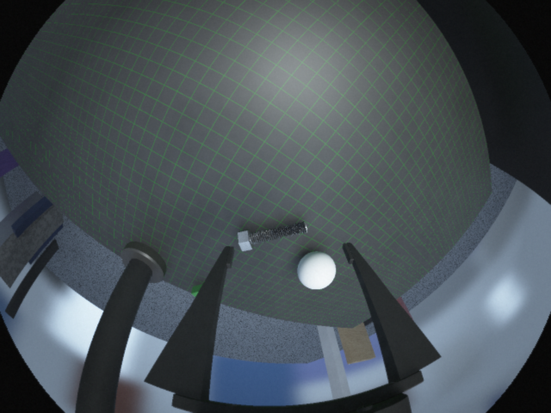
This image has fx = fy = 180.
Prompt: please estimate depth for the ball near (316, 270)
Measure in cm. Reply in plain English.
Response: Close to 22.8 centimeters.

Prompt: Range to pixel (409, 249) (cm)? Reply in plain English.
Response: Estimated at 30.5 centimeters.

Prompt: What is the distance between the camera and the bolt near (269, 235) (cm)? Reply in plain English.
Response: I'd say 22.6 centimeters.

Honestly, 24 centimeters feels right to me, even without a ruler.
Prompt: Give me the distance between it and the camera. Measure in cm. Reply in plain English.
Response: Looks like 22.6 centimeters.

